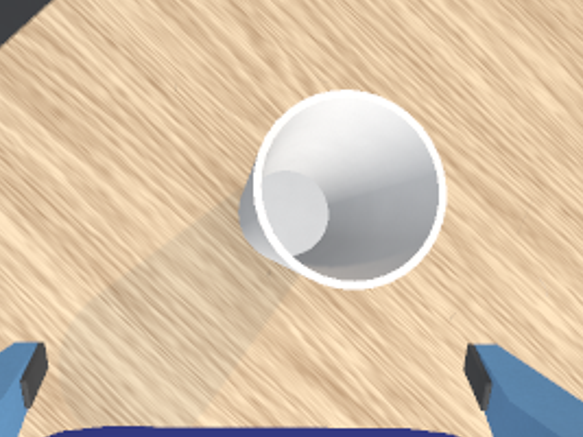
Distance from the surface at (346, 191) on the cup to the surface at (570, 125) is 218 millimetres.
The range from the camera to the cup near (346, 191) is 428 millimetres.
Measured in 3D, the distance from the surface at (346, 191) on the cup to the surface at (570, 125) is 218 millimetres.
